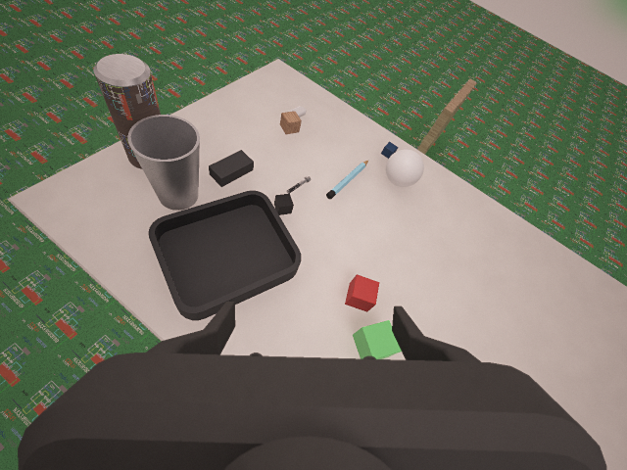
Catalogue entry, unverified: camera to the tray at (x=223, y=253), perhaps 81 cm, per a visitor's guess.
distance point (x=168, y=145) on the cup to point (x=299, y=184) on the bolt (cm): 18
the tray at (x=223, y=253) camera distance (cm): 38.9
